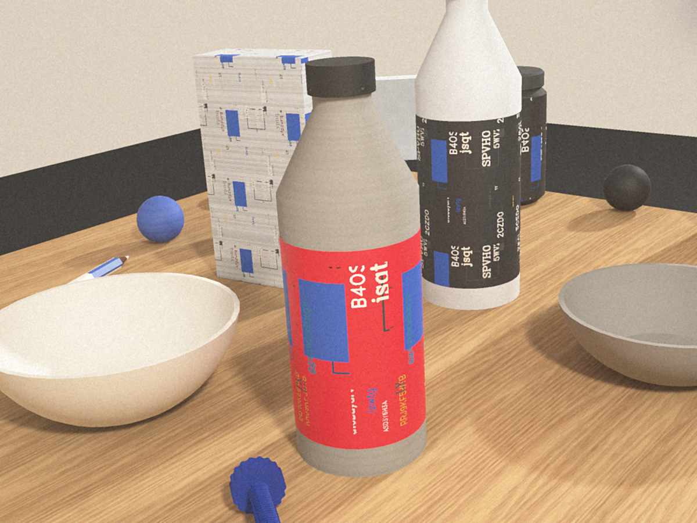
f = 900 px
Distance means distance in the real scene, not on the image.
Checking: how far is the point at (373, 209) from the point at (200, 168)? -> about 187.8 inches
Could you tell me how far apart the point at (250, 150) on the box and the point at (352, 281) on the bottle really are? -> about 10.4 inches
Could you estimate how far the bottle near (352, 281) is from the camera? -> about 15.2 inches
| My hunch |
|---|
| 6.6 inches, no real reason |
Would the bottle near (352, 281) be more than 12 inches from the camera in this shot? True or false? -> true
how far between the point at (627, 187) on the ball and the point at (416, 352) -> about 16.2 inches
